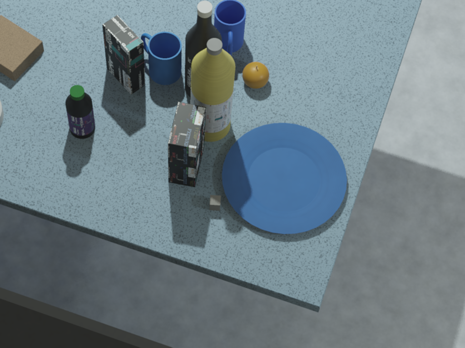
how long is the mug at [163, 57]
Roughly 0.12m at its longest.
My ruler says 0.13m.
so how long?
It's 0.13m long.
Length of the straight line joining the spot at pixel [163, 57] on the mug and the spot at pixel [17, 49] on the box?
0.35m
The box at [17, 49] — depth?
Depth: 2.69m.
